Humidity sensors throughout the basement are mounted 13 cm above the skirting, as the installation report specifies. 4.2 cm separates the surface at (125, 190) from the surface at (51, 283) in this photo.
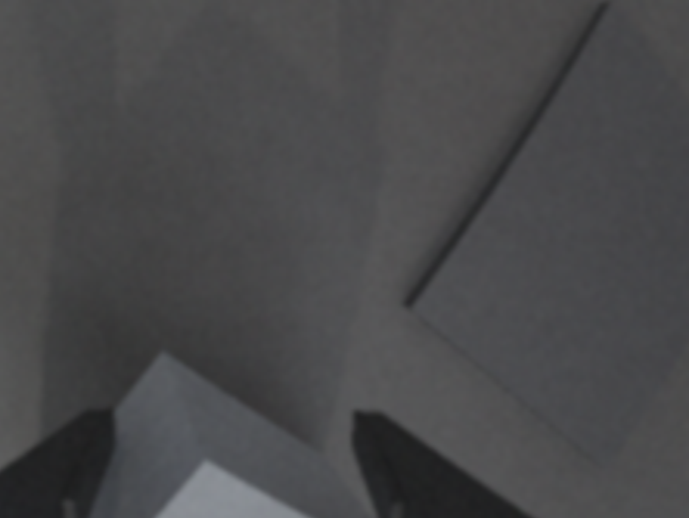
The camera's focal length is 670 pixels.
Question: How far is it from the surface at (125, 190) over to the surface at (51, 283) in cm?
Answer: 4.2

